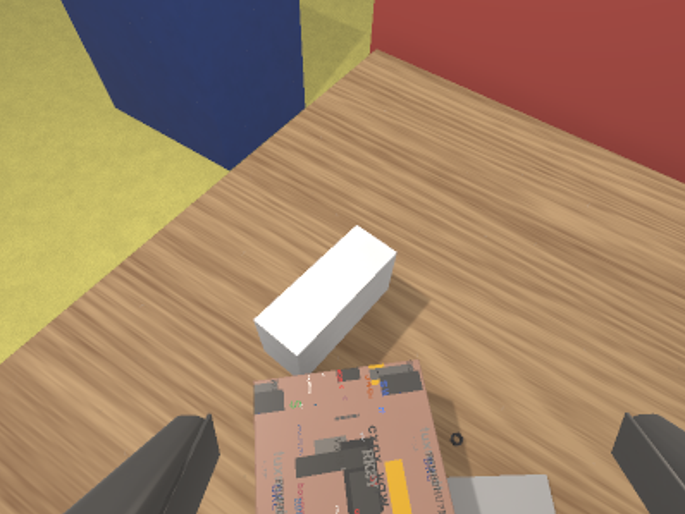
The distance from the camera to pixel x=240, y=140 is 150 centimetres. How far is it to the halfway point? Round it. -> 75 centimetres
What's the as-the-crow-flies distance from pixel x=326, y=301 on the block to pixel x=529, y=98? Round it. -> about 44 centimetres
